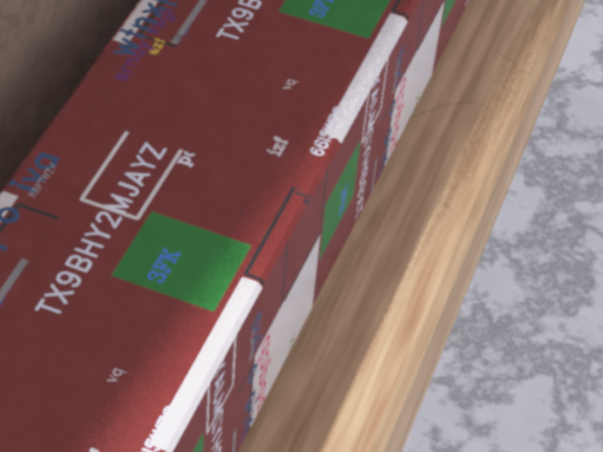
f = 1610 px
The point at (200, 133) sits 26 centimeters from the camera.
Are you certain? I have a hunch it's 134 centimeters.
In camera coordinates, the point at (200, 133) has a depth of 26 centimeters.
